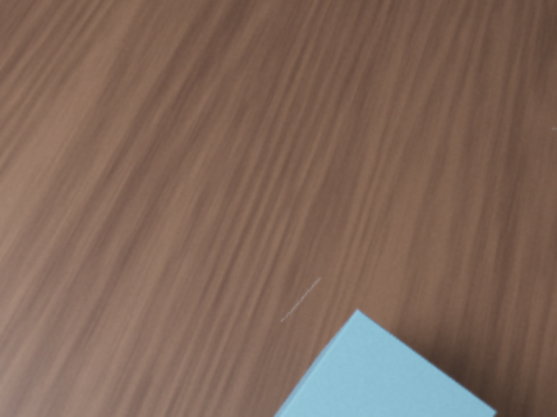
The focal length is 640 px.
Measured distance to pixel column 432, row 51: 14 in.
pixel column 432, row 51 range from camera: 14 in
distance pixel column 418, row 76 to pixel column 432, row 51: 0.8 in
